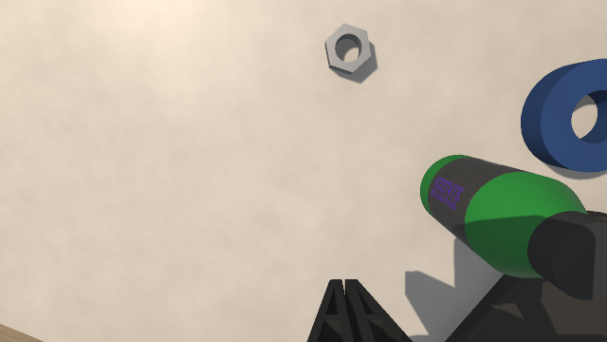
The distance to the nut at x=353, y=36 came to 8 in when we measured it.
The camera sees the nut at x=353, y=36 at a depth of 8 in.
